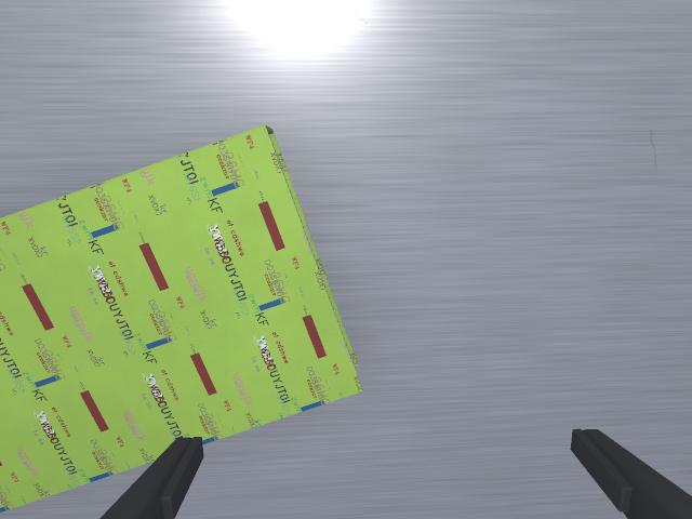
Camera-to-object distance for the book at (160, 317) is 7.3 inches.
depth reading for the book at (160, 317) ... 7.3 inches
